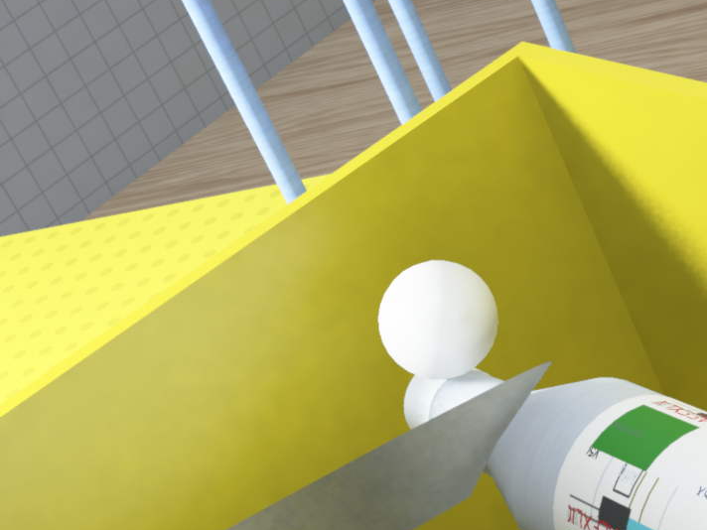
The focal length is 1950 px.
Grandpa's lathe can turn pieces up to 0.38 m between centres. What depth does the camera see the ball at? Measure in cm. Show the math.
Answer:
True size ≈ 3.9 cm
Edges: (396, 361), (480, 278)
Size in the image = √((480 - 396)² + (361 - 278)²) = 118 px
Depth = focal length · true size / size in the image = 1950 · 3.9 / 118 = 64.4 cm
